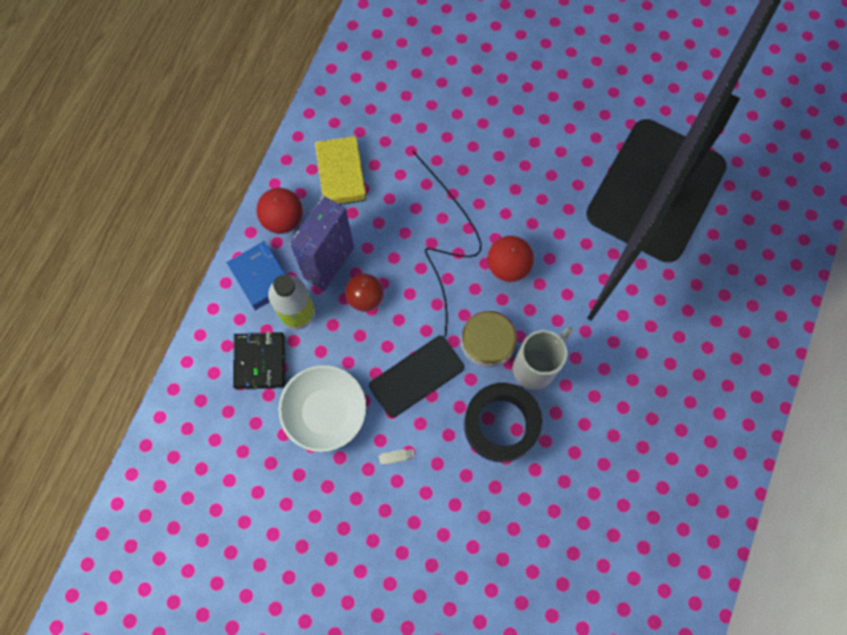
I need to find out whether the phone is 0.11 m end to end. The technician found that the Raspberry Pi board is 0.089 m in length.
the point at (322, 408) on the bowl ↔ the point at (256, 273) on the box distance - 0.24 m
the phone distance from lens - 1.32 m
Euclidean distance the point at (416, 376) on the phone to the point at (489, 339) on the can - 0.13 m
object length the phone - 0.14 m
